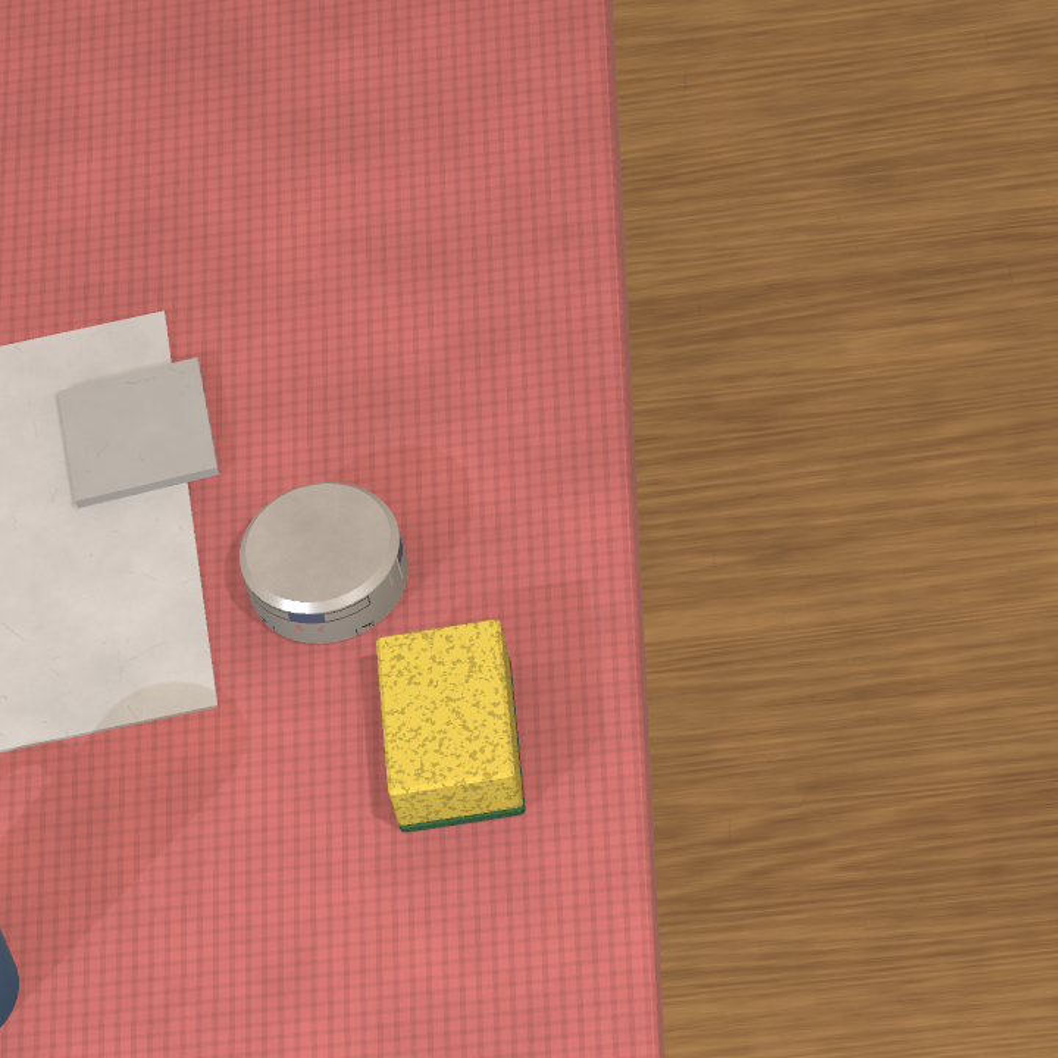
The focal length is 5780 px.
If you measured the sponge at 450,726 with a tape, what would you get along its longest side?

Maybe 0.11 m.

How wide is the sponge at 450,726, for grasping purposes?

0.07 m, roughly.

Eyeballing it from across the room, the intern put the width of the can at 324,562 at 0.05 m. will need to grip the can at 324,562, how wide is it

0.08 m

